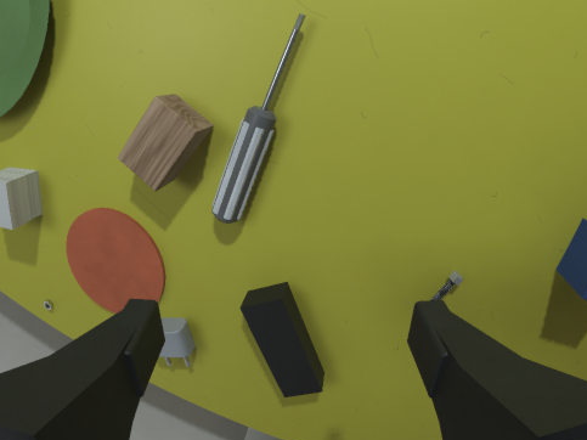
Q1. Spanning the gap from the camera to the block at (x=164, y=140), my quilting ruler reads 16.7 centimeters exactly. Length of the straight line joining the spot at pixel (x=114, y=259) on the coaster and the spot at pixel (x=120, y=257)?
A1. 0.5 centimeters

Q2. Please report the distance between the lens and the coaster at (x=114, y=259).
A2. 21.8 centimeters

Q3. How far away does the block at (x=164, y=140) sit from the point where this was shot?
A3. 16.7 centimeters

